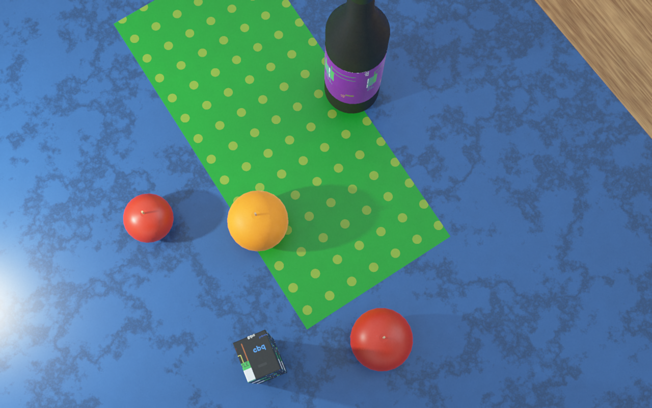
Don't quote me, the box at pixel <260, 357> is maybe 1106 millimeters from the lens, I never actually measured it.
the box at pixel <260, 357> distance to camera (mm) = 885
